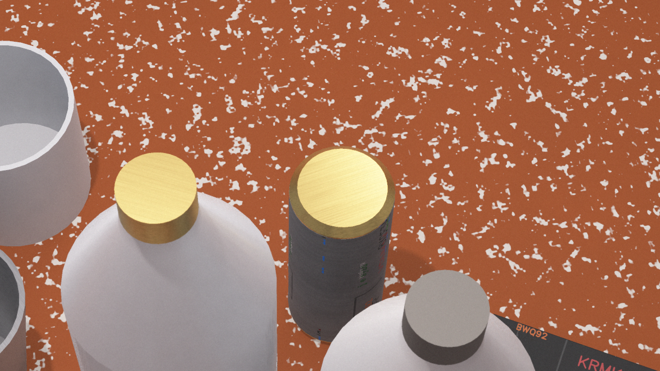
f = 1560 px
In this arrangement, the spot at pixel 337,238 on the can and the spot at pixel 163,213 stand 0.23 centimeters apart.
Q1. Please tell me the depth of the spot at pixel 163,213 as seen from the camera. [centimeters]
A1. 56.4 centimeters

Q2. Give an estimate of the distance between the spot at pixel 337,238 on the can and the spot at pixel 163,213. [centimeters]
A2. About 21.2 centimeters, going by the photo. Is 0.23 centimeters a typo?

